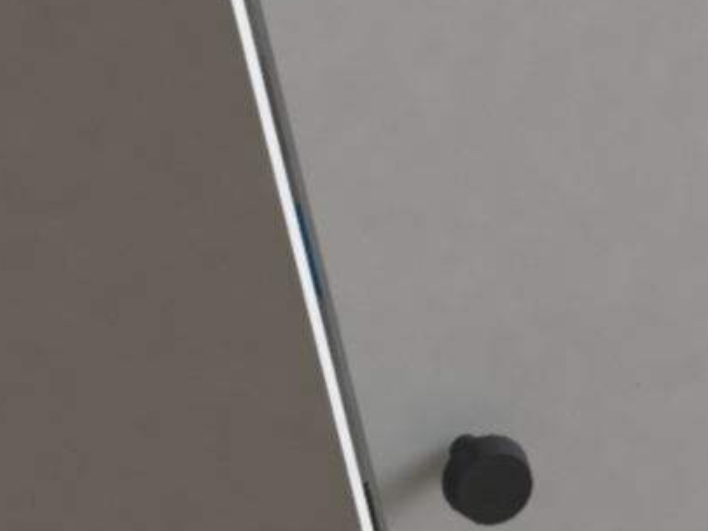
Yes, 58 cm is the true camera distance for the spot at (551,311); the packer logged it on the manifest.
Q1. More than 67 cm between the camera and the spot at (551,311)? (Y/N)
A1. N

